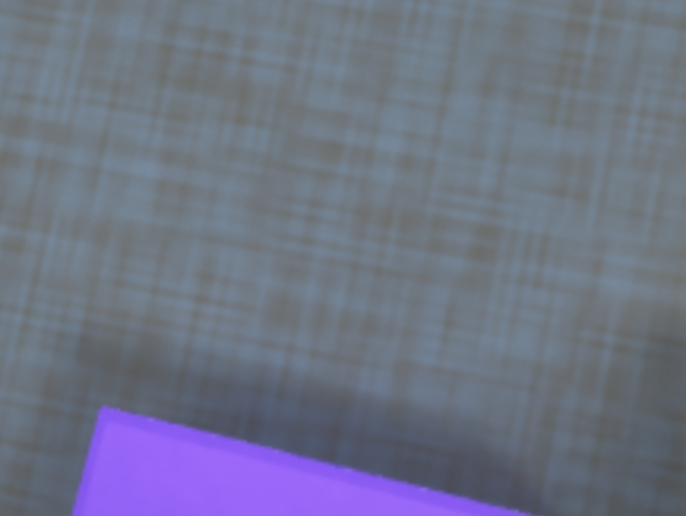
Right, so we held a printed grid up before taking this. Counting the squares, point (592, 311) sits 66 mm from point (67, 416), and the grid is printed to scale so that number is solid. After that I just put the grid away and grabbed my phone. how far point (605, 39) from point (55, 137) 71 mm.
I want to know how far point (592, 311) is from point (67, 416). 66 mm.
